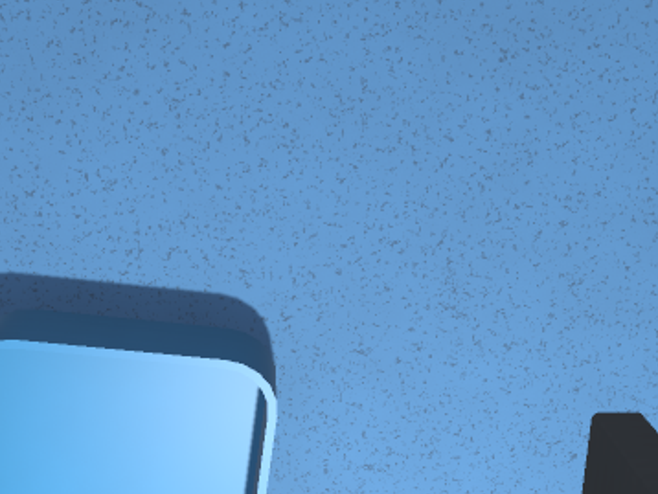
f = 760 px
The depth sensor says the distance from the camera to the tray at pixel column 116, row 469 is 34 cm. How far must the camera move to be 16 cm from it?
18 cm

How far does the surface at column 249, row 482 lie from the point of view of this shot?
about 35 cm

